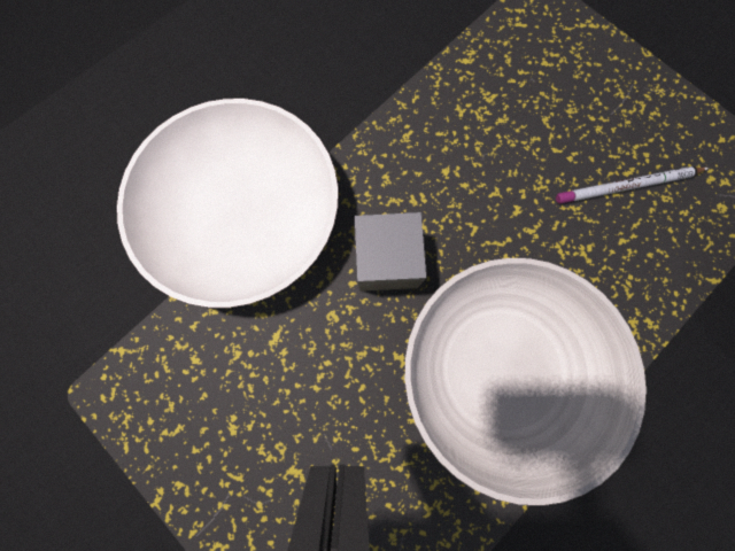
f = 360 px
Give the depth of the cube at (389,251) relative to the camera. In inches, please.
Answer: Approximately 8.1 in
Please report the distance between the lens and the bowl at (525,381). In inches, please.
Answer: Approximately 8.8 in
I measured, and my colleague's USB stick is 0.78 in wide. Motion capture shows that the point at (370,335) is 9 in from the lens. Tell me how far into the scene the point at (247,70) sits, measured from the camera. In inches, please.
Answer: Approximately 10.4 in
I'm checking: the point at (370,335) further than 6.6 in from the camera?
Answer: Yes
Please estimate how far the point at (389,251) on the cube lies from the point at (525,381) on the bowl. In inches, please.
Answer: Approximately 4.5 in
